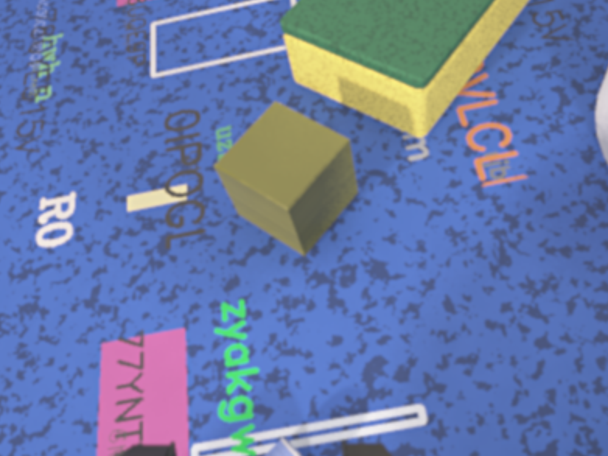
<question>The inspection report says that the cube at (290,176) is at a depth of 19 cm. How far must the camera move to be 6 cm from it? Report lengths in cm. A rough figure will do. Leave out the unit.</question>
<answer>13</answer>
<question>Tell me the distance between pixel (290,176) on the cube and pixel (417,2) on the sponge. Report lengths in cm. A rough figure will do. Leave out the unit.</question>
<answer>9</answer>
